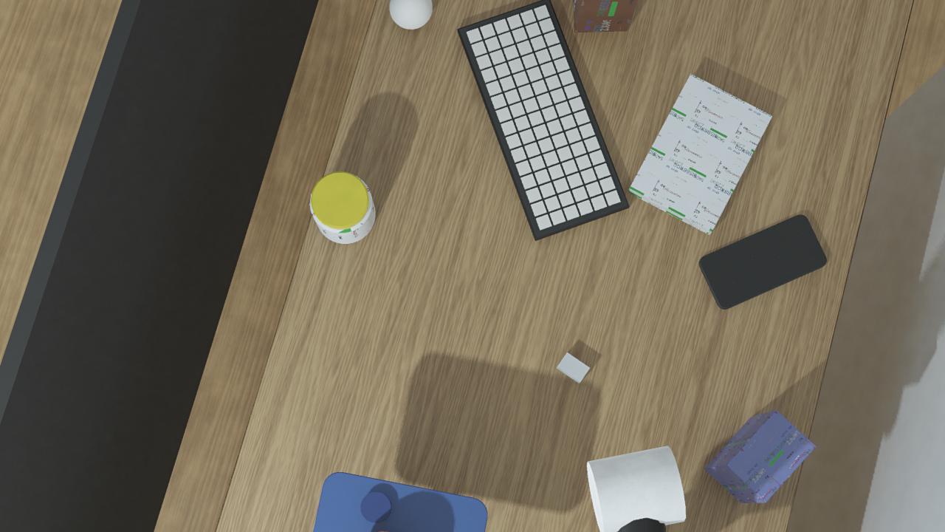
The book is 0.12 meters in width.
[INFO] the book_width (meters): 0.12
